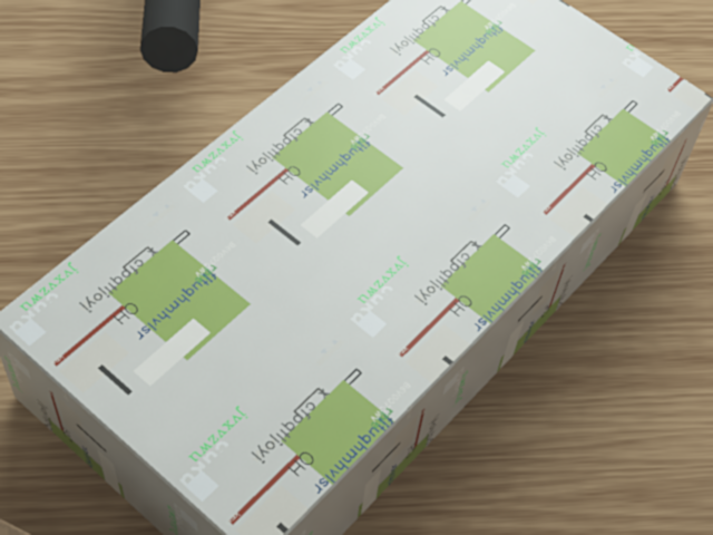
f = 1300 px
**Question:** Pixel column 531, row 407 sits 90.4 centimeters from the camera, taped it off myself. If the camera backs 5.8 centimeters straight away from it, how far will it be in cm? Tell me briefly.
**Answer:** It works out to 96.2 centimeters.

